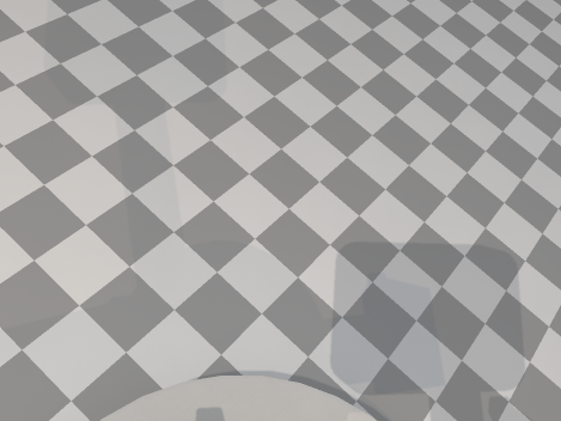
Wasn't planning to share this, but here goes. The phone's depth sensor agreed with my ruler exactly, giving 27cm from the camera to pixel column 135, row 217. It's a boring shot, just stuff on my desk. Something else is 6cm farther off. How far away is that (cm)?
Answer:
33cm
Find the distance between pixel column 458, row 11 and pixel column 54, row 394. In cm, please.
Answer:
39.8cm
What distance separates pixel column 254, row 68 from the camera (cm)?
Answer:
35.3cm
